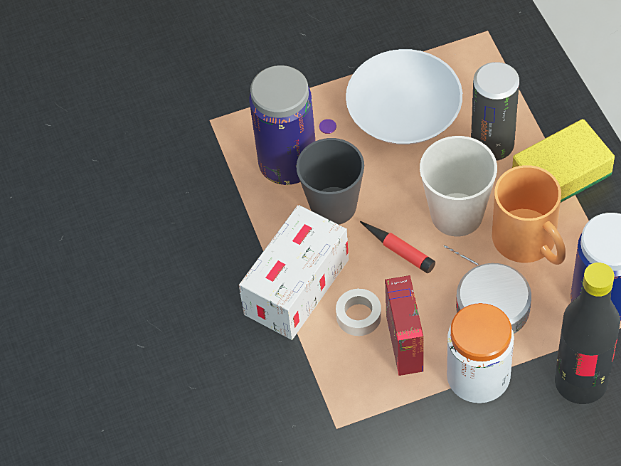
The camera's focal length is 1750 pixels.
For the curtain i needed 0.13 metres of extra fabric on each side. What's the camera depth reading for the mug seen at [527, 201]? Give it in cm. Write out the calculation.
True span ≈ 7.4 cm
Endpoints: (493, 214), (558, 214)
Span in the image = 558 - 493 = 65 px
Depth = focal length × true span / span in the image = 1750 × 7.4 / 65 = 199.2 cm
